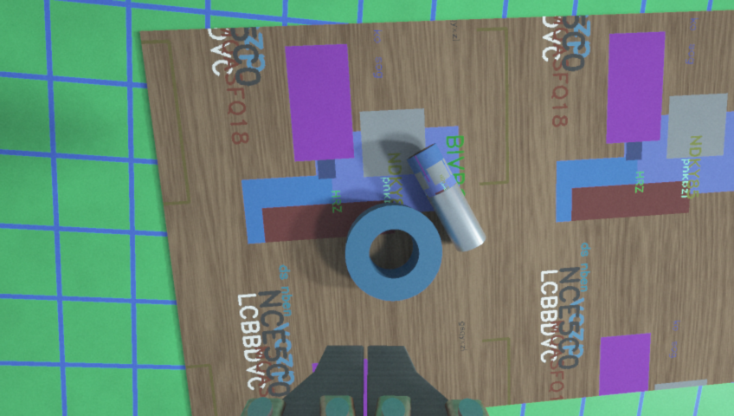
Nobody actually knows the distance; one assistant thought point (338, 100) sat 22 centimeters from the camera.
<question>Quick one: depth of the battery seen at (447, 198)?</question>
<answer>The depth is 18.7 centimeters.</answer>
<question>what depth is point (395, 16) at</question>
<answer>Roughly 19.5 centimeters.</answer>
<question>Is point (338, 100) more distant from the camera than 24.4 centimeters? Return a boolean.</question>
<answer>false</answer>
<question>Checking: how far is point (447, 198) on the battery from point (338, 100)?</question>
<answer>I'd say 9.5 centimeters.</answer>
